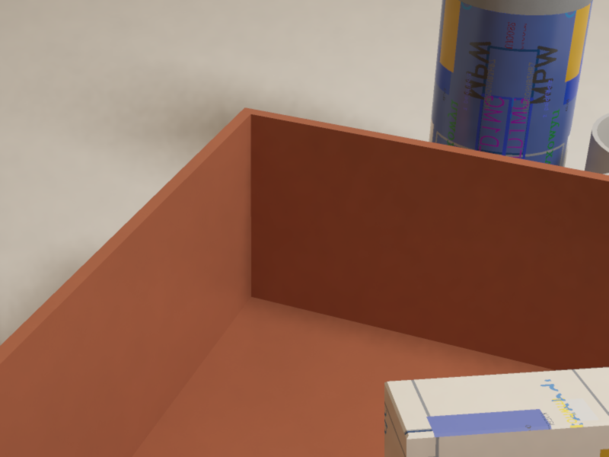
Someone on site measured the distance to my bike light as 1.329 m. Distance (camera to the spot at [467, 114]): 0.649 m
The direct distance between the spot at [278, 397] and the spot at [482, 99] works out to 0.218 m.
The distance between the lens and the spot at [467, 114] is 0.649 m.
